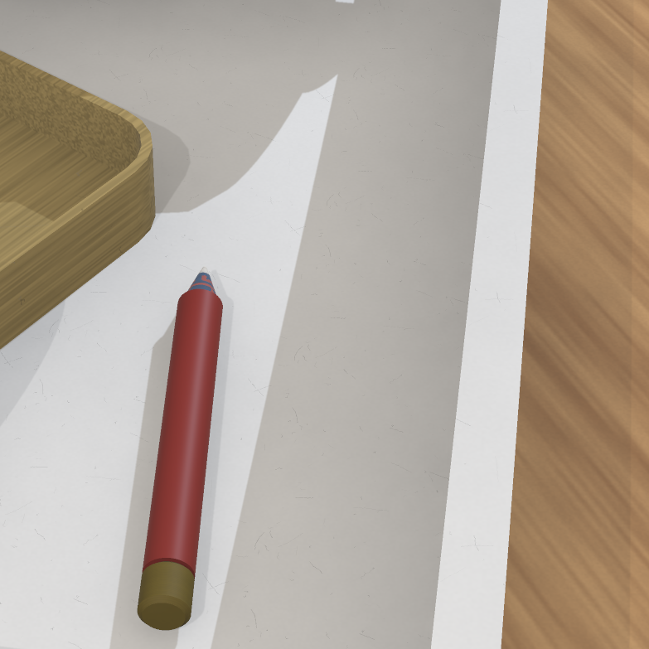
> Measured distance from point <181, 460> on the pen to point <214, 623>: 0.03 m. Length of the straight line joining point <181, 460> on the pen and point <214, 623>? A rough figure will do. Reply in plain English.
Straight line: 0.03 m.
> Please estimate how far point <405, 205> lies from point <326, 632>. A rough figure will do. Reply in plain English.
Straight line: 0.11 m.
